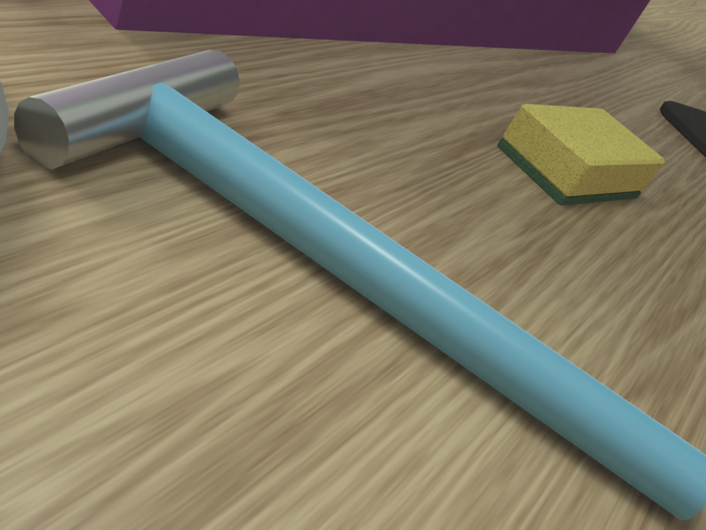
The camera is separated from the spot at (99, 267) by 25.6 centimeters.
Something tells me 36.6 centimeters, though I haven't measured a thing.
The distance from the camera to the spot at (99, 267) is 25.6 centimeters.
